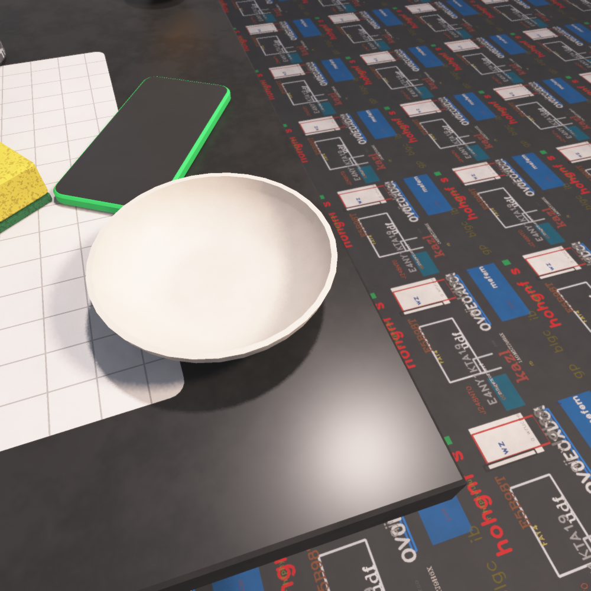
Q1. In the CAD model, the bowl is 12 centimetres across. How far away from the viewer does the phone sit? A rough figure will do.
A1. That's 33 centimetres.

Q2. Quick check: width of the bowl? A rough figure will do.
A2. From what you told me, 12 centimetres.

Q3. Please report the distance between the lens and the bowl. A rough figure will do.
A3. The depth is 26 centimetres.

